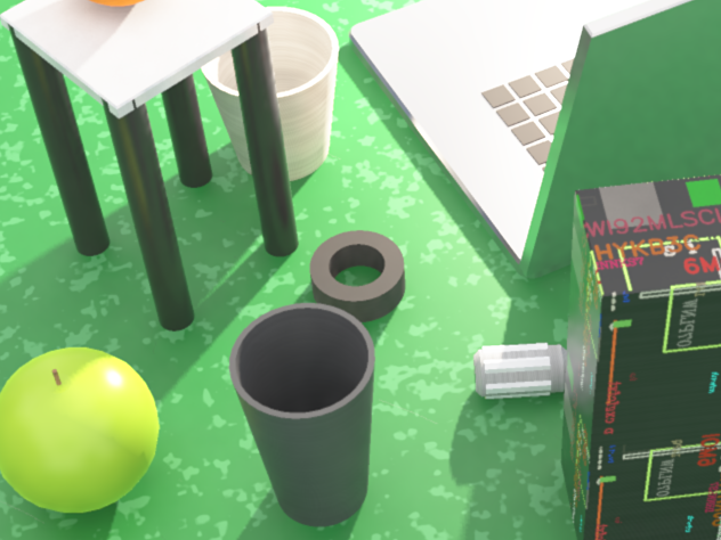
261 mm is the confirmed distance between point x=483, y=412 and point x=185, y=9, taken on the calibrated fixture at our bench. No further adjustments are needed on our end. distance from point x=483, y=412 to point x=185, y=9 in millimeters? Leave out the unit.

261

